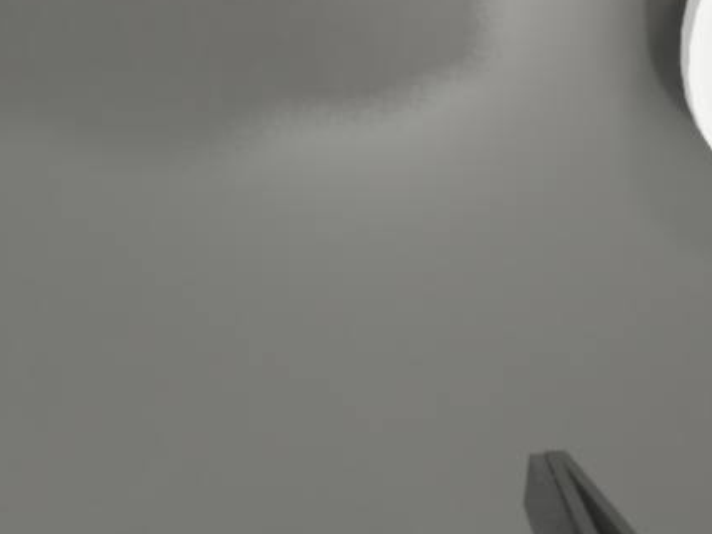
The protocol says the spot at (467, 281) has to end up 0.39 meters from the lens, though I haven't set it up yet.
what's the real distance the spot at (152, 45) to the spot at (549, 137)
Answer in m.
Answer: 0.108
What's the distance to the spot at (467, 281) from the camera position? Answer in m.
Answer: 0.239
